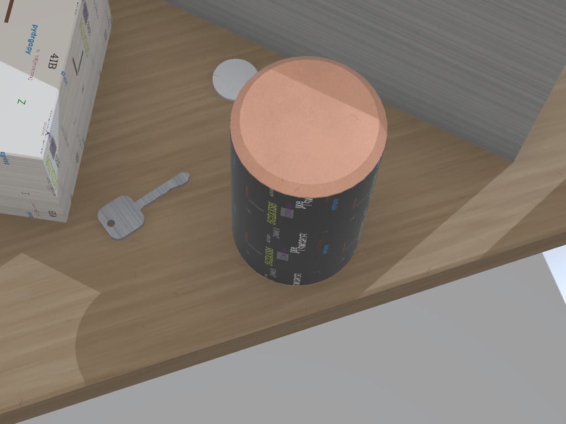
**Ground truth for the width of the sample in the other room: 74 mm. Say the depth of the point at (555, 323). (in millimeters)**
Around 1308 mm.

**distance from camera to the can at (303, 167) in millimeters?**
The can at (303, 167) sits about 462 mm away.

